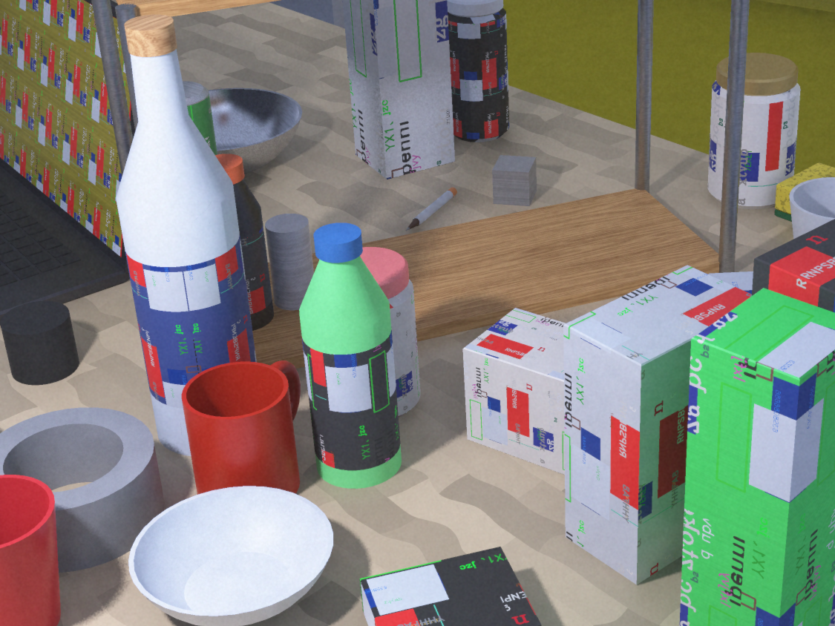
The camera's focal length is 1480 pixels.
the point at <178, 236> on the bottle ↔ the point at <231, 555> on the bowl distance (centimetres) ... 20.6
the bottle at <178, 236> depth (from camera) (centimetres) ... 94.8
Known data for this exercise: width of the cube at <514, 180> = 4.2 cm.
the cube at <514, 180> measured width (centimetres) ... 4.2
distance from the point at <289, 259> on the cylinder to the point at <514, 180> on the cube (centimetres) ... 29.1
